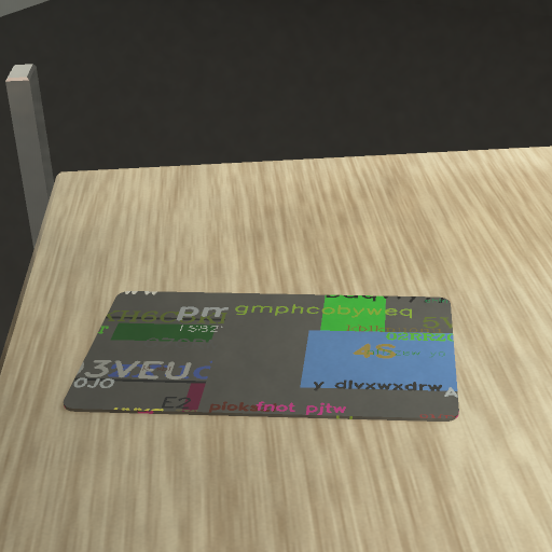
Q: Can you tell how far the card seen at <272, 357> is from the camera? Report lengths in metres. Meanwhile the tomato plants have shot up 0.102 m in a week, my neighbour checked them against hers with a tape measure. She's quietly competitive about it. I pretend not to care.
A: ~0.241 m.
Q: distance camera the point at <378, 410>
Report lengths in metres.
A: ~0.22 m.
